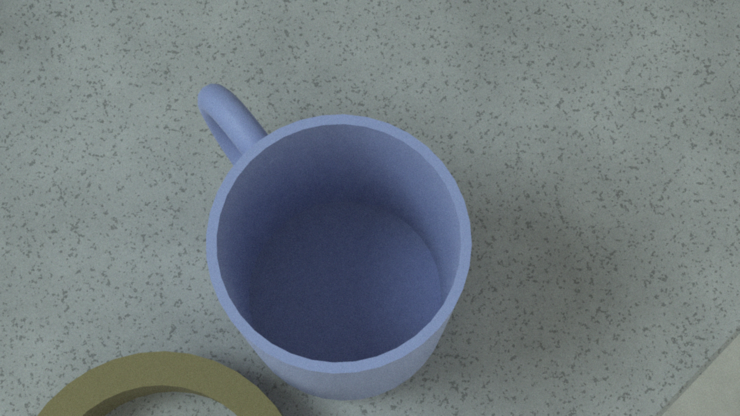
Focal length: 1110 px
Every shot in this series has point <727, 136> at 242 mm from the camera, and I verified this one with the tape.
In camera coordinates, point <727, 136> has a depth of 242 mm.
